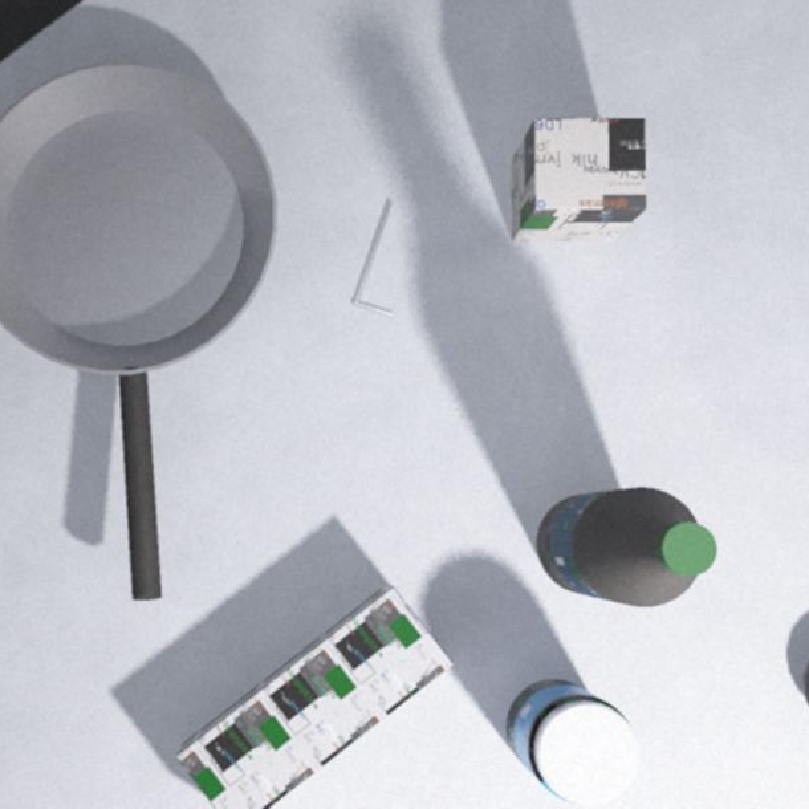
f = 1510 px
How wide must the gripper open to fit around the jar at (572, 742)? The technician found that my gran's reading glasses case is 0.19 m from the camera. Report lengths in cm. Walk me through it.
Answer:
Distance from the camera ~ 99.2 cm
Edges: (536, 777), (609, 704)
Apparent size = sqrt((609 - 536)**2 + (777 - 704)**2) = 103 px
True size = distance from the camera * apparent size / focal length = 99.2 * 103 / 1510 = 6.8 cm
